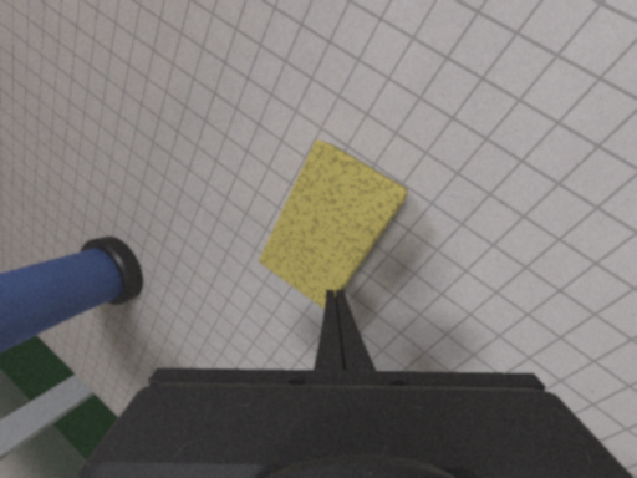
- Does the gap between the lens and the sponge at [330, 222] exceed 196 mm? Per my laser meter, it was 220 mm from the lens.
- yes
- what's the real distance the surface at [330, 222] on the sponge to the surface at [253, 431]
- 163 mm
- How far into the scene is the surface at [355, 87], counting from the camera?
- 222 mm
